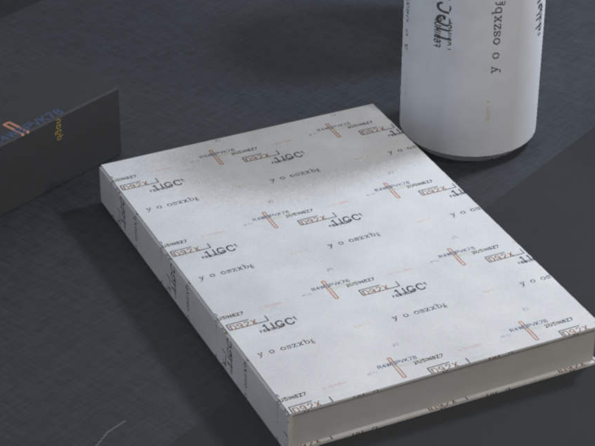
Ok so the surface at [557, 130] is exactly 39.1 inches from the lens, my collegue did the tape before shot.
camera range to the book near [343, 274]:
33.3 inches.
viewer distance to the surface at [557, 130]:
39.1 inches.
